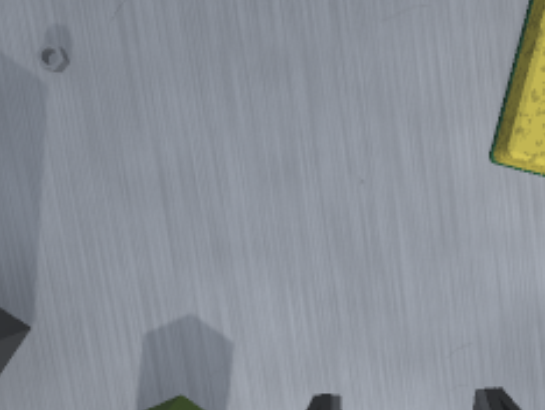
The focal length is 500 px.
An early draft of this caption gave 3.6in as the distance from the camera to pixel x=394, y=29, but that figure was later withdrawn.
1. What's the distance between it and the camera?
8.4in
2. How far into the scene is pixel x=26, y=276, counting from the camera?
9.2in
